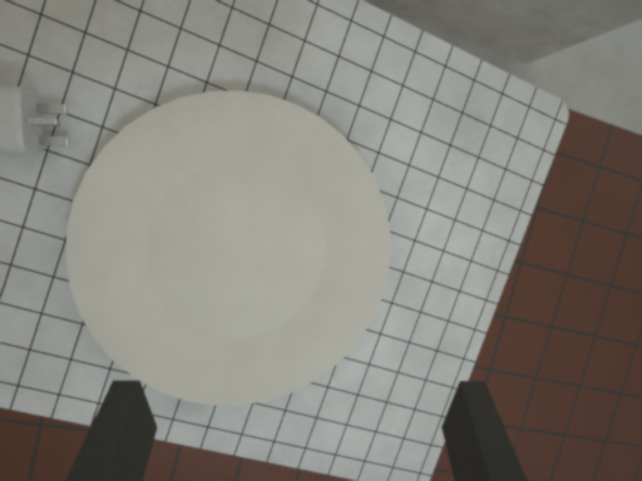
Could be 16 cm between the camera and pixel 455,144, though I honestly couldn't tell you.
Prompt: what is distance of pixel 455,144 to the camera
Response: about 38.3 cm

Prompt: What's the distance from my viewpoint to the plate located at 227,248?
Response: about 34.9 cm

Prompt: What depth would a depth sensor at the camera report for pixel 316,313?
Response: about 36.8 cm

